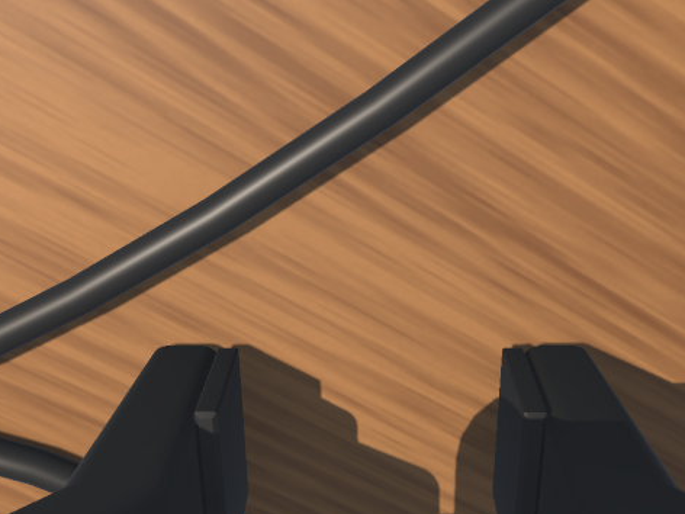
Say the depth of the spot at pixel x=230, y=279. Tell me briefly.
Estimated at 9.2 cm.
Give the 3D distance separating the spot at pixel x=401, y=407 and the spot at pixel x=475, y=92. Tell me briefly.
Straight line: 3.9 cm.
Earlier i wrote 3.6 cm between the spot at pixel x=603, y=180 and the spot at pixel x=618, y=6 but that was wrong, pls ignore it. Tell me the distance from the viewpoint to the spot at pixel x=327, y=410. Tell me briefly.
9.9 cm from the camera.
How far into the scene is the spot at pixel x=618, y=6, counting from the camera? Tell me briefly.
Maybe 8 cm.
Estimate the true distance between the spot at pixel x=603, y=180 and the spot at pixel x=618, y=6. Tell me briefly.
Close to 1.8 cm.
